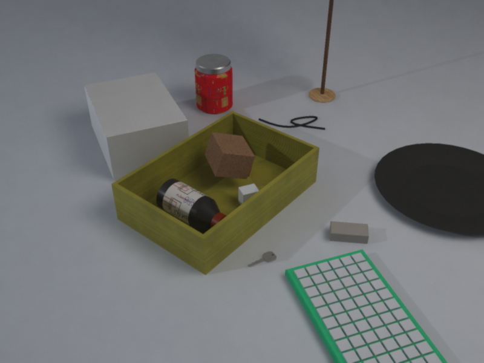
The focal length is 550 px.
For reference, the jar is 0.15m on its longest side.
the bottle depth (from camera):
1.03m
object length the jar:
0.15m
